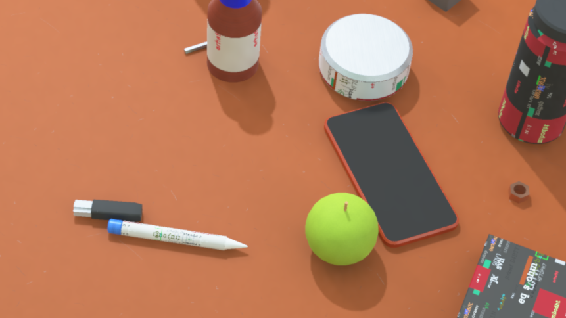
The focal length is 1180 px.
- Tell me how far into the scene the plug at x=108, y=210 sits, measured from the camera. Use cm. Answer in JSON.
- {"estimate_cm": 98.7}
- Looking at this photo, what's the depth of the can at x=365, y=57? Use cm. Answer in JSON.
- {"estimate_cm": 107.8}
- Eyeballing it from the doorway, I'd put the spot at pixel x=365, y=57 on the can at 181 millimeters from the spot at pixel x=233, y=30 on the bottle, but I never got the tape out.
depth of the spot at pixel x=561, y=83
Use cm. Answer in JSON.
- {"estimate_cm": 100}
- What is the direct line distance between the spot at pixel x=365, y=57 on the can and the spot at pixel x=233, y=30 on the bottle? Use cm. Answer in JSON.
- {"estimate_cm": 12.6}
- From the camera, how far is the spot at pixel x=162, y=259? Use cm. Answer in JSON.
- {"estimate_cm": 97.5}
